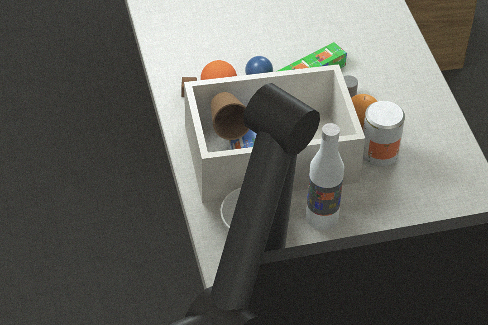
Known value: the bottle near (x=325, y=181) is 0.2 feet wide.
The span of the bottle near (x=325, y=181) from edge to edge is 0.2 feet.
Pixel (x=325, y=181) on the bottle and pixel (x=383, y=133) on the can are 0.7 feet apart.
